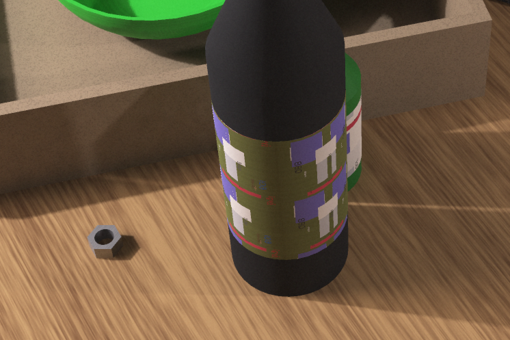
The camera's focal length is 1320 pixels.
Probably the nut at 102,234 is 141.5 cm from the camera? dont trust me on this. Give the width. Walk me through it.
Depth ≈ 85.3 cm
Edge pixels: (88, 241), (122, 241)
Size in the image = 122 − 88 = 34 px
True size = depth × size in the image / focal length = 85.3 × 34 / 1320 = 2.2 cm
